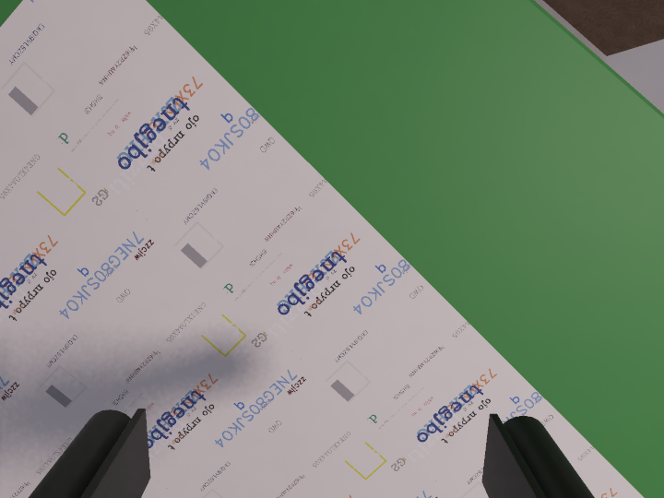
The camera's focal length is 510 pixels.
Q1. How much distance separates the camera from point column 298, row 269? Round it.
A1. 17 cm.

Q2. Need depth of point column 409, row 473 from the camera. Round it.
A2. Estimated at 19 cm.

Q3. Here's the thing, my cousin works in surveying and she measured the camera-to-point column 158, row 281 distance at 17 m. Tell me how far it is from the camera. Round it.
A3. Roughly 17 cm. The 17 m figure must have the wrong number or unit.

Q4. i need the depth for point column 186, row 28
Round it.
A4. Roughly 15 cm.

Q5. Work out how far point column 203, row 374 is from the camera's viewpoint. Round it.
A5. The depth is 17 cm.

